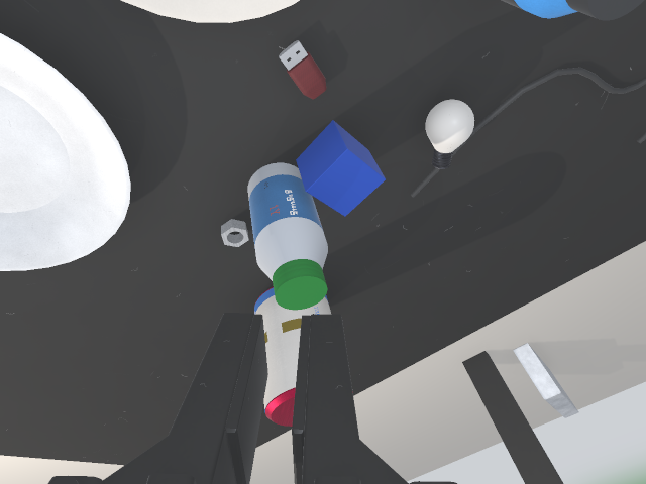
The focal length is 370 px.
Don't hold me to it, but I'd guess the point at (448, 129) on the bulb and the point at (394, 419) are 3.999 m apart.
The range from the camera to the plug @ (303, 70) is 0.214 m.
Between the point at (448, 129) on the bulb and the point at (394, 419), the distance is 2.765 m.
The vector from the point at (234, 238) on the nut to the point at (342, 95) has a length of 0.138 m.
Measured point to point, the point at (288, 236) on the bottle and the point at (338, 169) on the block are 0.055 m apart.
